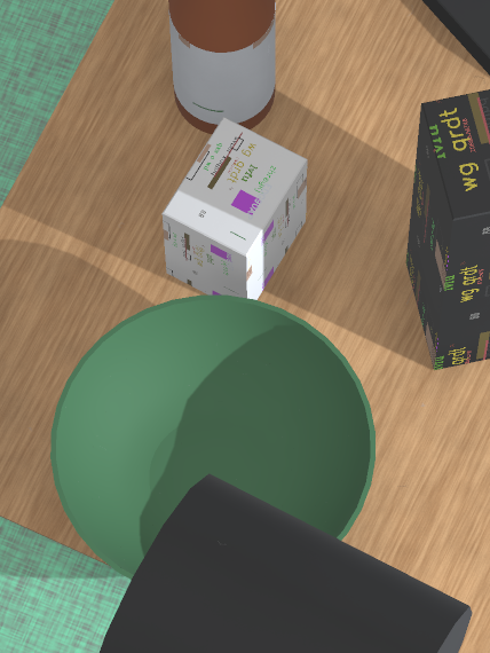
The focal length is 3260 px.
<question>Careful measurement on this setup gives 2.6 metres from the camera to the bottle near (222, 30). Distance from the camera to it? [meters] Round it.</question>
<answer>2.6 metres.</answer>
